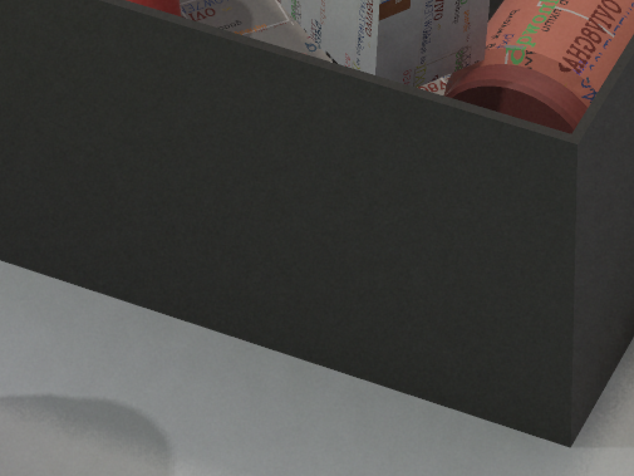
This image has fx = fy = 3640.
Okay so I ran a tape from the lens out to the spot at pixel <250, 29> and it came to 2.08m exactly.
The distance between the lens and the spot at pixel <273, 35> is 2.08m.
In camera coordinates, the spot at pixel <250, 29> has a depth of 2.08m.
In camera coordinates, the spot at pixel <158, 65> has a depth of 1.82m.
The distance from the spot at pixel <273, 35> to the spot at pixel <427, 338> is 0.28m.
